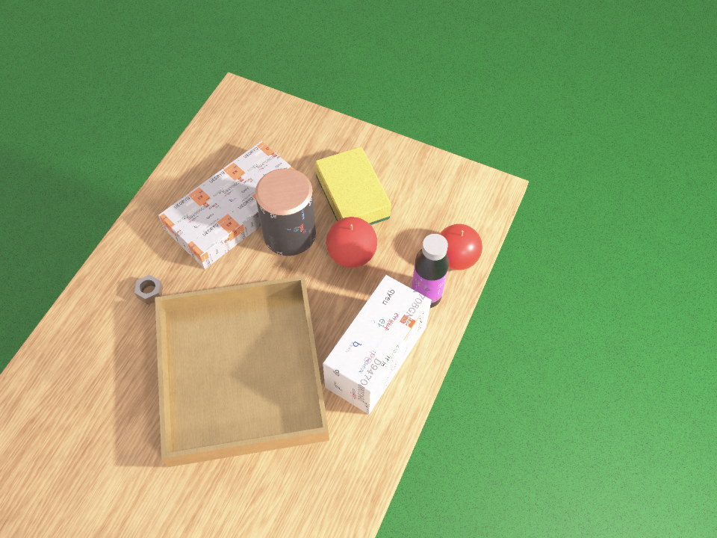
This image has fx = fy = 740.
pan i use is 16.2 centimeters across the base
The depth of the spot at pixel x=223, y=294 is 97.1 centimeters.
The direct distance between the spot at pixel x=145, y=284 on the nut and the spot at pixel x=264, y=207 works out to 20.3 centimeters.
